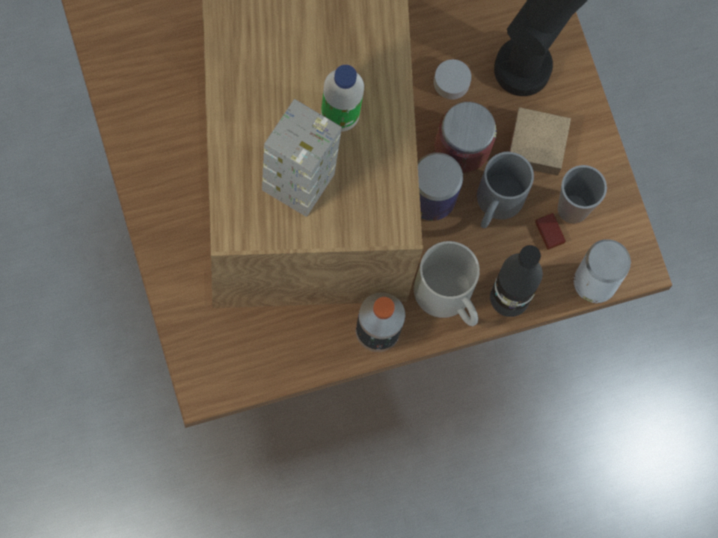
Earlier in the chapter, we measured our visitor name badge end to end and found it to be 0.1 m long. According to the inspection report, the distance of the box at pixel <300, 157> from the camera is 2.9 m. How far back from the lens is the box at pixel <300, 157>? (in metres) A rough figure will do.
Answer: 2.9
